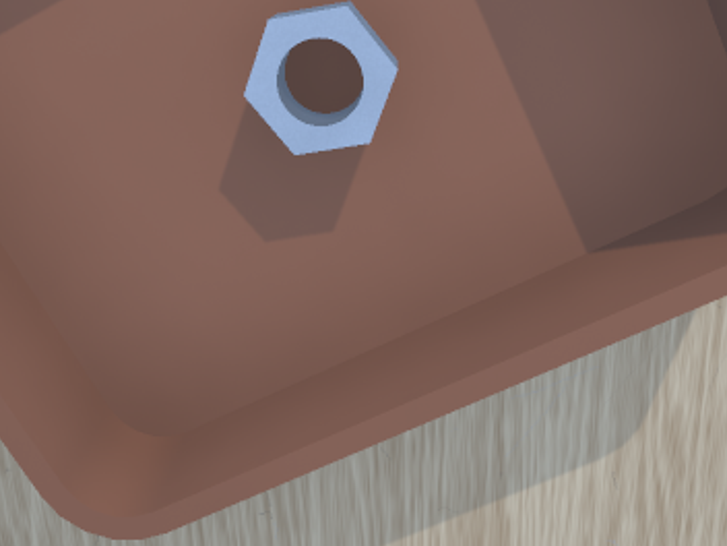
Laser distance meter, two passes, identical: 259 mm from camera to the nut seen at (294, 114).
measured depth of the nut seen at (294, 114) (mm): 259
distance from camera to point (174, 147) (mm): 280
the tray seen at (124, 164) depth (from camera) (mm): 283
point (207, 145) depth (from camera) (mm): 280
